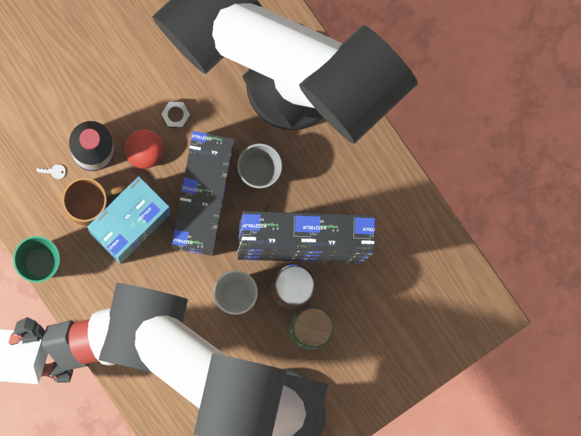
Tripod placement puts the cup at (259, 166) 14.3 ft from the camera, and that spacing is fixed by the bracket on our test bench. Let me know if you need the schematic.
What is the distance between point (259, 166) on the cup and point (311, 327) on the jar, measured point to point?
0.9 ft.

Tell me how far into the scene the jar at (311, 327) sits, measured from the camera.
13.9 ft.

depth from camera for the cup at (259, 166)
14.3 ft.

